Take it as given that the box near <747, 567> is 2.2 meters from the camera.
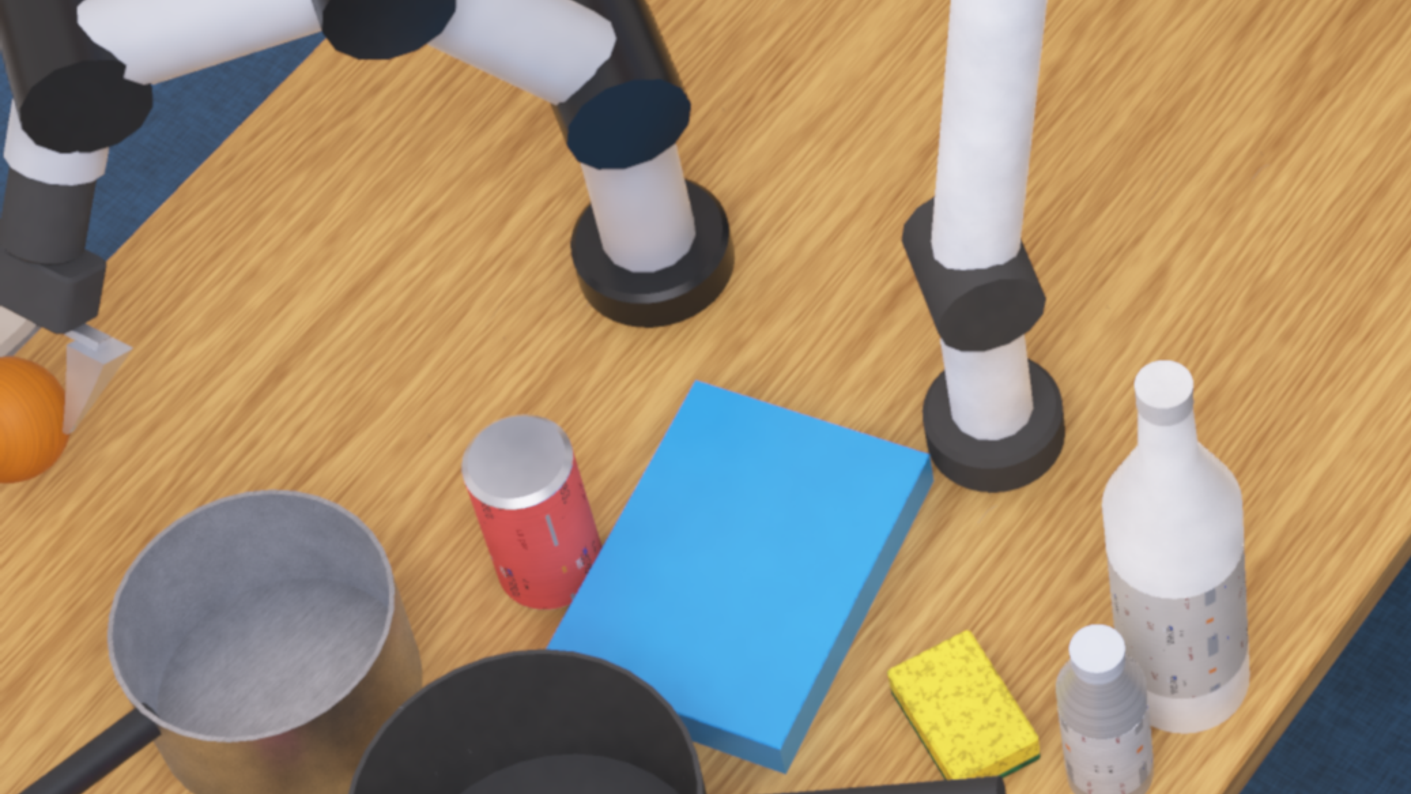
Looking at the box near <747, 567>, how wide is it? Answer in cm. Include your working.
Distance = 220.0 cm (from the question)
Edge pixels: (626, 504), (861, 623)
Apparent size = sqrt((861 - 626)^2 + (623 - 504)^2) = 263 px
Focal length: about 3660 px
Physical size = distance * apparent size / focal length = 220.0 * 263 / 3660 = 15.8 cm
